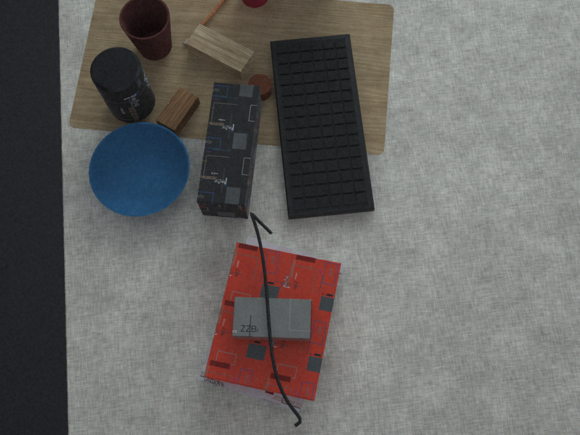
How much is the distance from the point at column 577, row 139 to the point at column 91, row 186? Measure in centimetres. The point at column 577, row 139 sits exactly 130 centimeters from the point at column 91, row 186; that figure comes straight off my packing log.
130 centimeters
